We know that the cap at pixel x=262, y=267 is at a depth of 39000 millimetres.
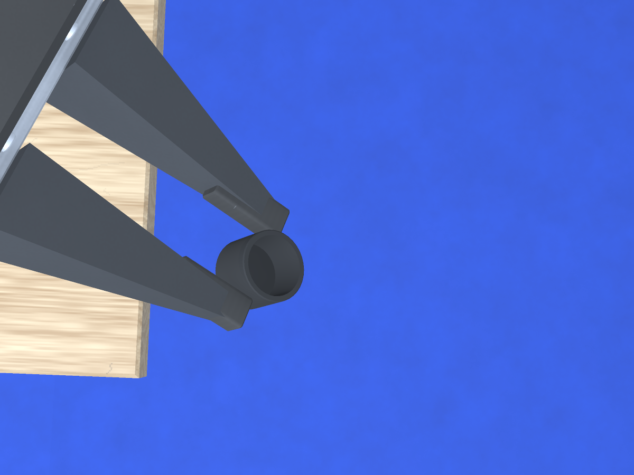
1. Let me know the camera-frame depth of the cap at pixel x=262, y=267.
It looks closer to 322 millimetres, so I'd double-check that 39000 millimetres.
